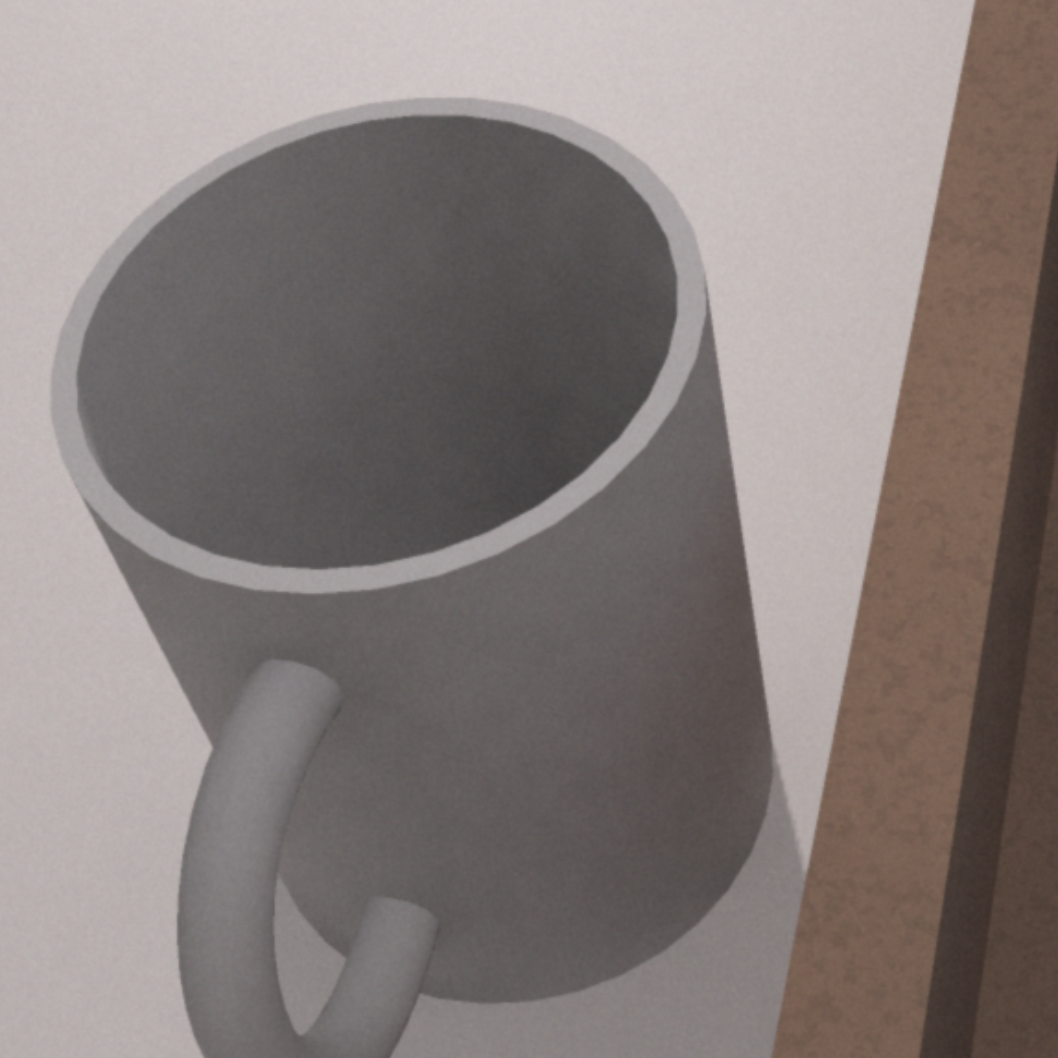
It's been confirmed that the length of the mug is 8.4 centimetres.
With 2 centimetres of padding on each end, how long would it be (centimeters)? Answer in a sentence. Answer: That would be 12.4 centimetres.
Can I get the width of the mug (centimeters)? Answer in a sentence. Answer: The width of the mug is 4.9 centimetres.
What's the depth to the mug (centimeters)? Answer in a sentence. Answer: The distance between the lens and the mug is 17 centimetres.
